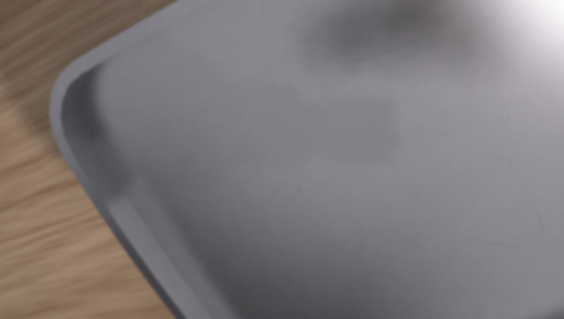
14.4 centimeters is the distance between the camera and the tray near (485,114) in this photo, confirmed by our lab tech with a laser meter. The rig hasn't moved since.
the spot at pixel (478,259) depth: 16.5 centimeters
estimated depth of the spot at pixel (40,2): 16.3 centimeters
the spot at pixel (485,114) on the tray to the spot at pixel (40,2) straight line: 13.3 centimeters
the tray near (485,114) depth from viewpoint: 14.4 centimeters
